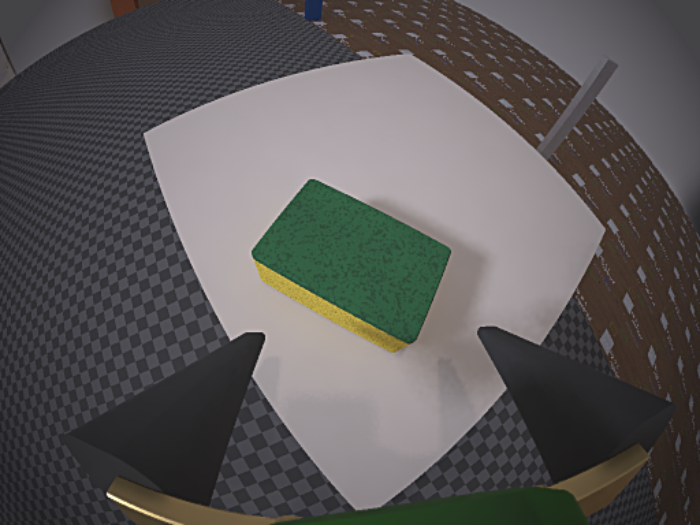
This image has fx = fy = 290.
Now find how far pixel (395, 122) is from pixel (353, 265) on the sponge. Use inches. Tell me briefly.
Straight-line distance, pixel (353, 265) on the sponge to pixel (395, 122): 7.3 inches.
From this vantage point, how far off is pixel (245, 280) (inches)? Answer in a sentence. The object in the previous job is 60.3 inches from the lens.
The camera is separated from pixel (245, 280) by 6.9 inches.
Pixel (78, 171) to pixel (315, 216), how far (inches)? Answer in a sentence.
A straight line from pixel (78, 171) to pixel (315, 216) would be 10.6 inches long.
